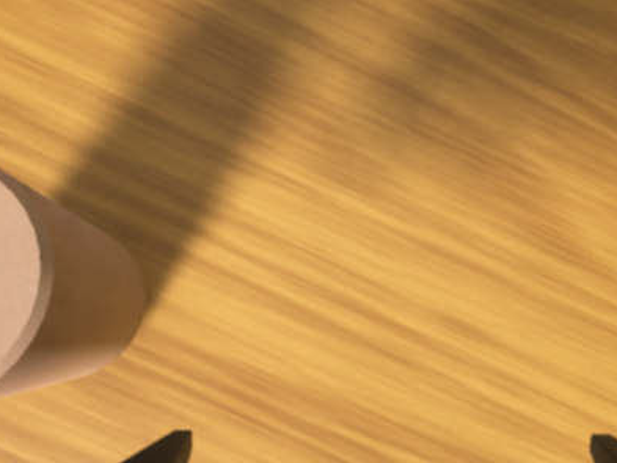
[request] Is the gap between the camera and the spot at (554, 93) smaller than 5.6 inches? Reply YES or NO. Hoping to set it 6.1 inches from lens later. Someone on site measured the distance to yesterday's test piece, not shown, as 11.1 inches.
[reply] NO.
